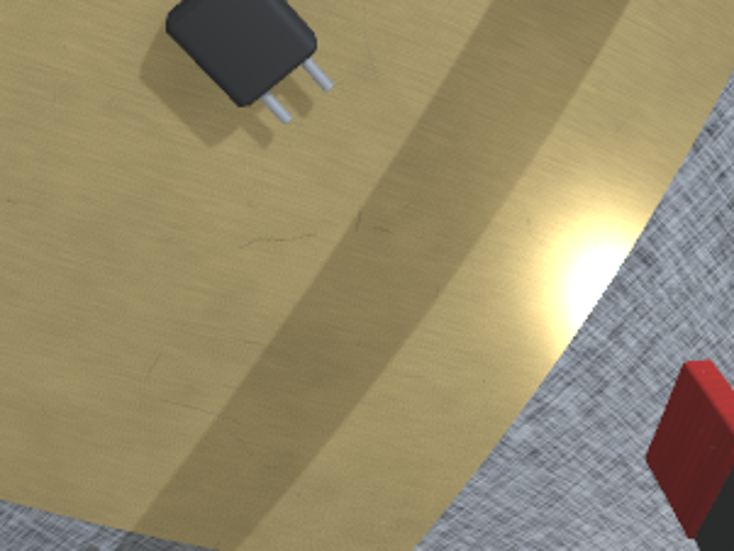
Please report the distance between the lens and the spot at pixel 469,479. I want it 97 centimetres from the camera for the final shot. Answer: 41.1 centimetres.
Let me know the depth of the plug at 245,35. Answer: 24.1 centimetres.
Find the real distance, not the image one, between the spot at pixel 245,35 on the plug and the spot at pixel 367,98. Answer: 5.8 centimetres.
